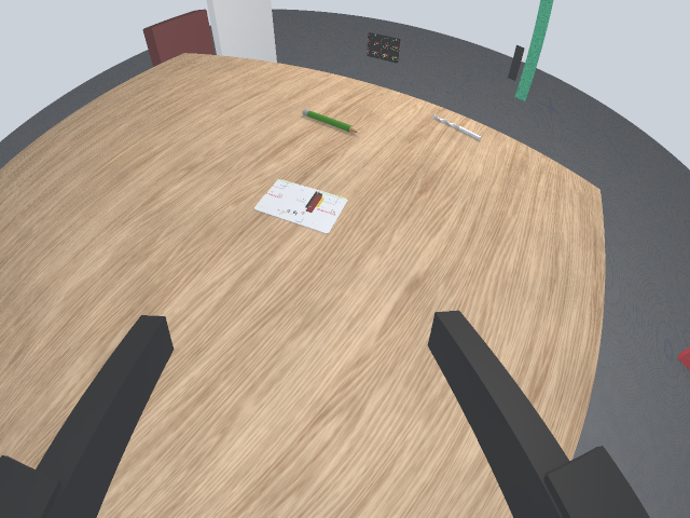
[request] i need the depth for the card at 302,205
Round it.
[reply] 32 centimeters.
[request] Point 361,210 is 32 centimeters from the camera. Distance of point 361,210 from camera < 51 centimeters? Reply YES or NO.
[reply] YES.
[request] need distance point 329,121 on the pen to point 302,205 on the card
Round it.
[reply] 17 centimeters.
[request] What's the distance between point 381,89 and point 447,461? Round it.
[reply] 56 centimeters.
